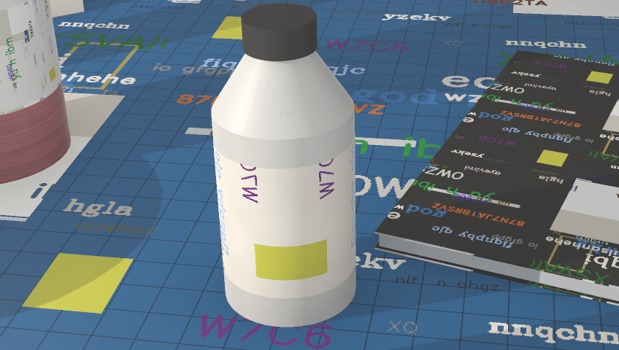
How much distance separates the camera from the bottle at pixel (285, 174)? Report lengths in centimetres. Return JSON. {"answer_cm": 42}
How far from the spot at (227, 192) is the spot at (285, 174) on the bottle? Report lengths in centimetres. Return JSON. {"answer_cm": 3.1}
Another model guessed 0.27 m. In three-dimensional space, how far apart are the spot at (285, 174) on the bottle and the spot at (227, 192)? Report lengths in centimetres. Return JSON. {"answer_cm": 3.1}
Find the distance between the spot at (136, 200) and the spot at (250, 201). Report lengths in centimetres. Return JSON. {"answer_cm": 14.2}
